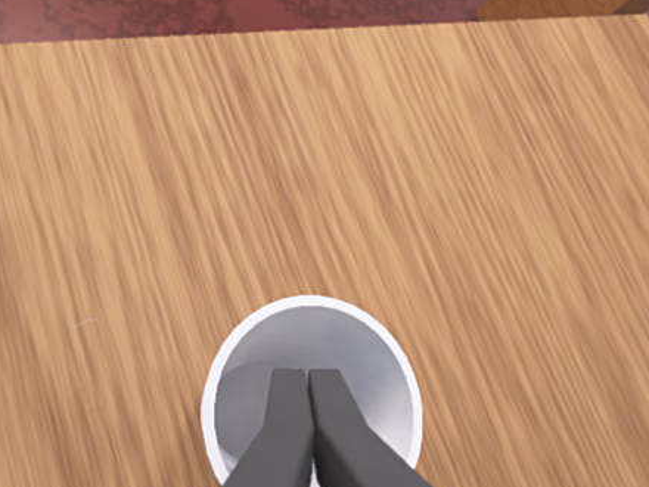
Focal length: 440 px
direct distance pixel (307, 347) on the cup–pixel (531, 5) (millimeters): 1871
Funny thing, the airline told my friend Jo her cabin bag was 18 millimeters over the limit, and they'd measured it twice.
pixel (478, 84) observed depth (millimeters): 338
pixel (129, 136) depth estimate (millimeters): 216
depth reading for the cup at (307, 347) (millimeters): 171
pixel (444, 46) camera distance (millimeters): 338
